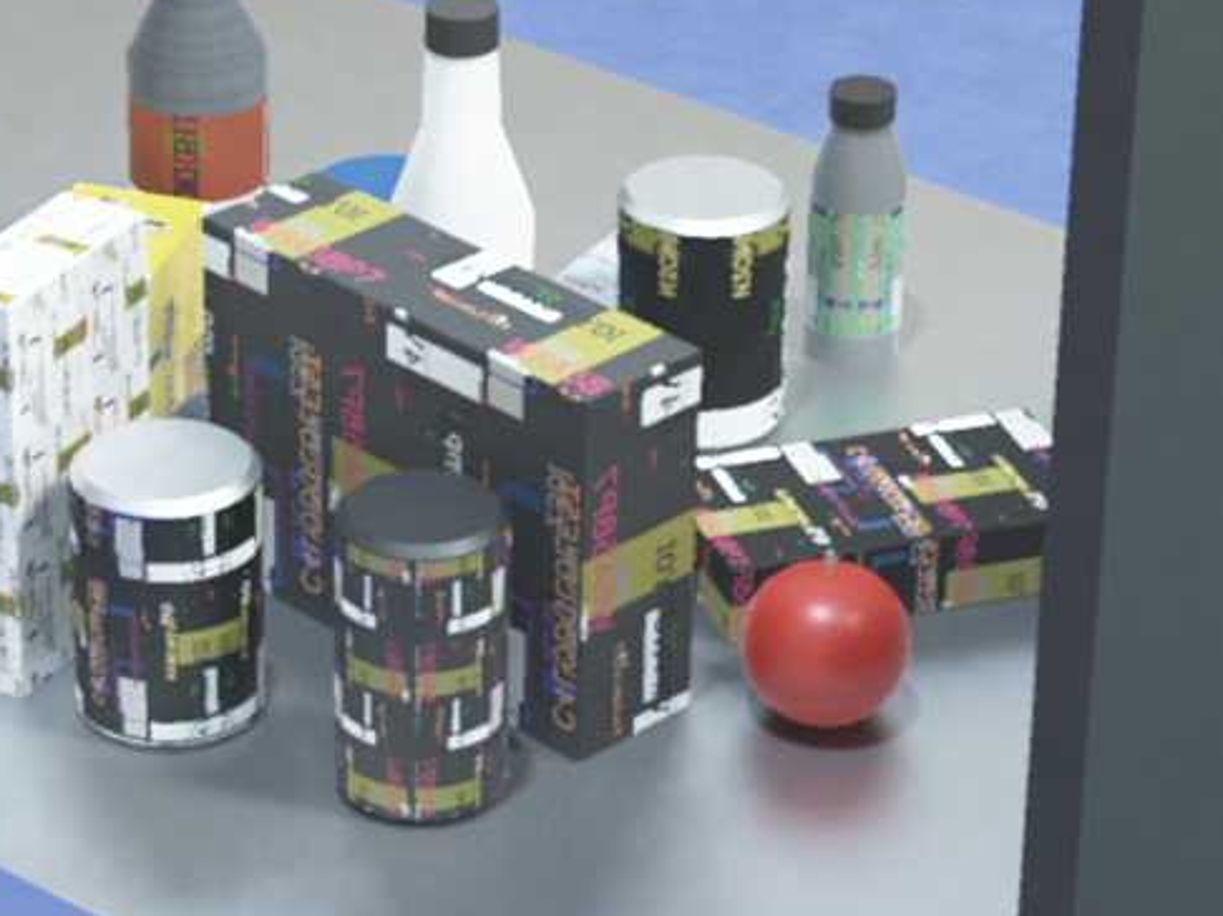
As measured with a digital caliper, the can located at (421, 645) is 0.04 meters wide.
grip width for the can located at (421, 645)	0.04 meters
